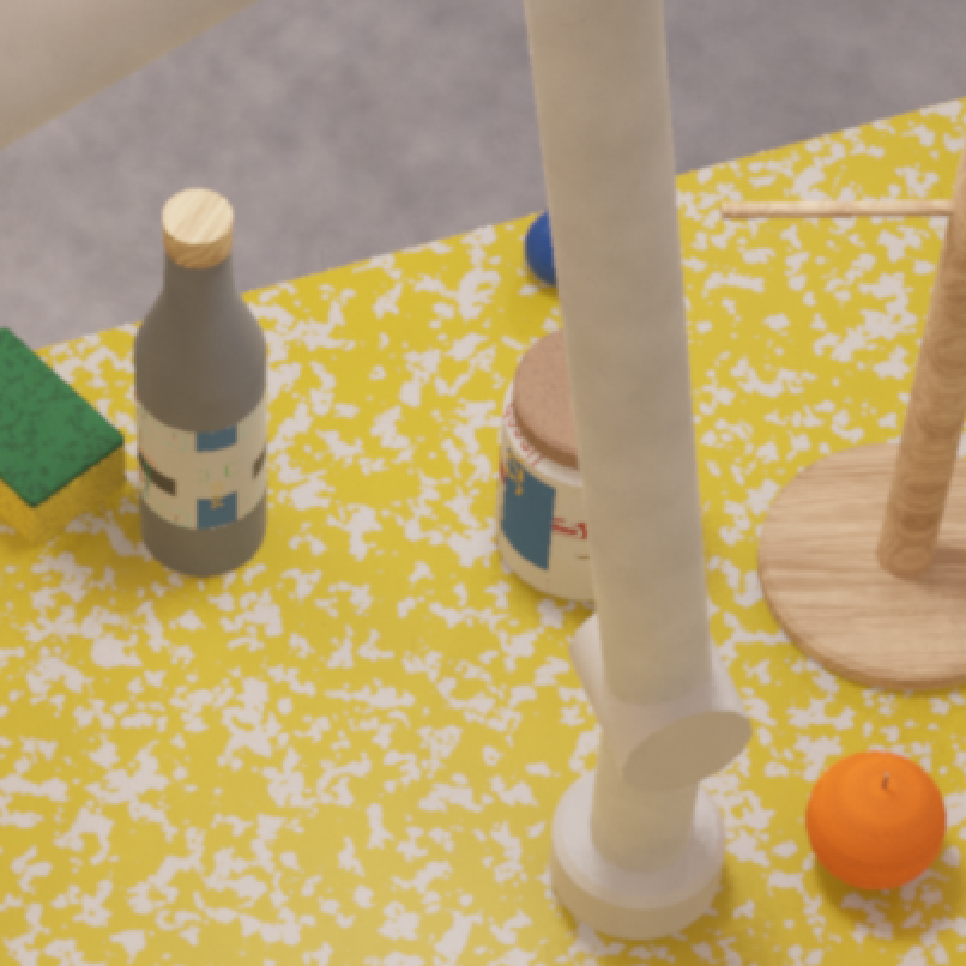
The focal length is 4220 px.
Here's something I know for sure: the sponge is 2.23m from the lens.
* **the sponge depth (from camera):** 2.23m
